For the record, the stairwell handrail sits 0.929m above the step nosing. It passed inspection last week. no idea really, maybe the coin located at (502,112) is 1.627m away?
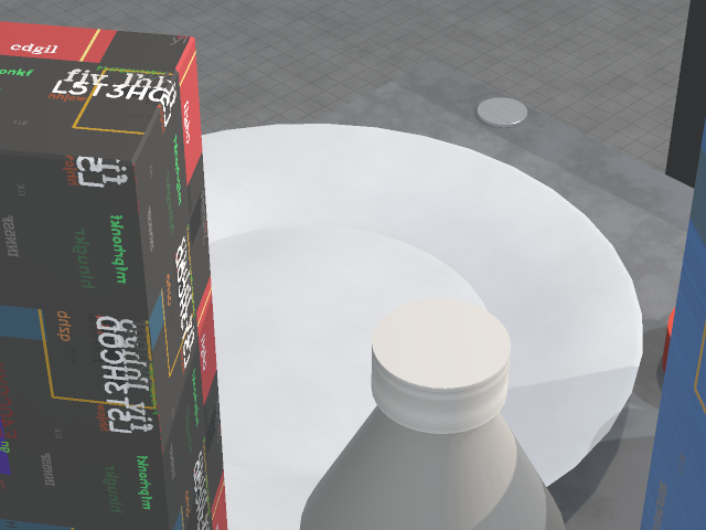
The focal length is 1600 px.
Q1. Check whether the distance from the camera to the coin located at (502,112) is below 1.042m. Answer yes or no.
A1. yes

